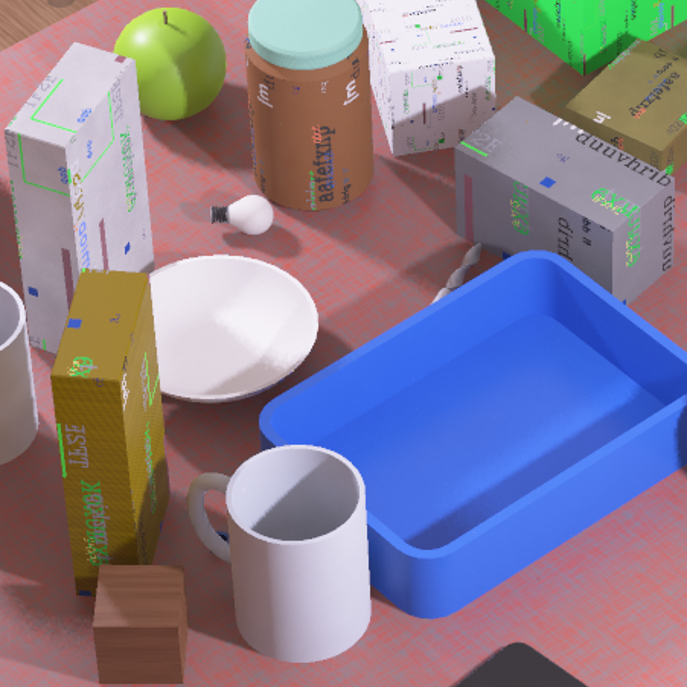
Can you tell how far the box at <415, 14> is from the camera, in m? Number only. 2.9
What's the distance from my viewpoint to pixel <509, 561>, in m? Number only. 2.6
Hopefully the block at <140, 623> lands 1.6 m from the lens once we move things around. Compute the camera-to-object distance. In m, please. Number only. 2.5
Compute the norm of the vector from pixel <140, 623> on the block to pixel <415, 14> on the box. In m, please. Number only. 0.5
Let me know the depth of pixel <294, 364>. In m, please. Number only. 2.7
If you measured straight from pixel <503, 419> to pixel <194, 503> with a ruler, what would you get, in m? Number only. 0.2
